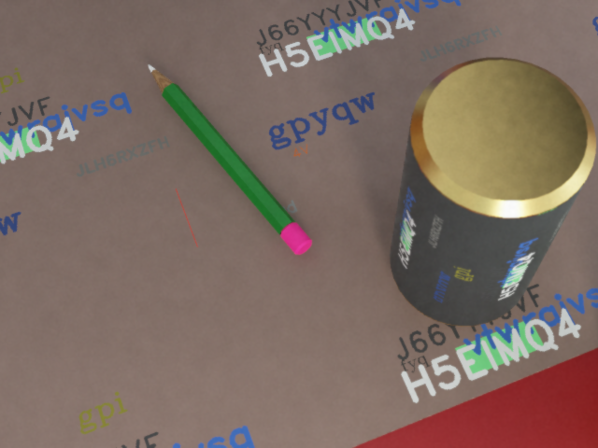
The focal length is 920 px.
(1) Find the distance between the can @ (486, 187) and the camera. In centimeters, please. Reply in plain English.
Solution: 31.2 cm or so.
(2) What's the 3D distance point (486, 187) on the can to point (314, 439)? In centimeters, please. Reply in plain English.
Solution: The distance is about 14.8 cm.
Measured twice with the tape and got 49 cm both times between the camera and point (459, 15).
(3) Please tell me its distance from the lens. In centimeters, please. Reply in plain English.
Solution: 49 cm from the camera.
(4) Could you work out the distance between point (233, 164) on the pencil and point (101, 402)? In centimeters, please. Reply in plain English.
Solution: Straight line: 12.6 cm.
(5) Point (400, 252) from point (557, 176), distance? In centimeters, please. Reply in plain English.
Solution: I get 9.6 cm.
